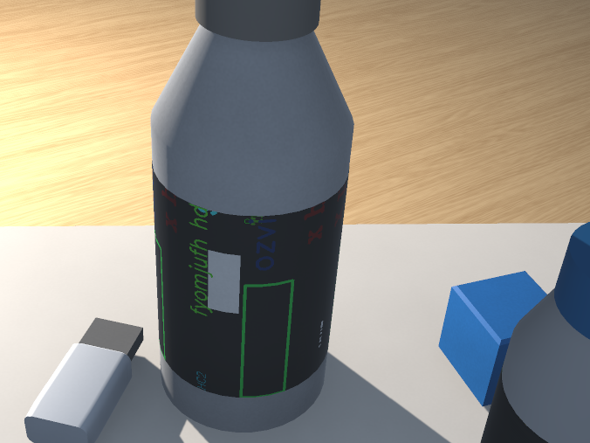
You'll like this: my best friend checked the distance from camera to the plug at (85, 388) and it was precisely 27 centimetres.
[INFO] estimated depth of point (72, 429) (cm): 25.9
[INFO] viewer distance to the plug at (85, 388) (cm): 27
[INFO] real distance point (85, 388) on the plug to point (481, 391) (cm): 13.5
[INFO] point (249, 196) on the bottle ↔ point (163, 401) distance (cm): 9.9
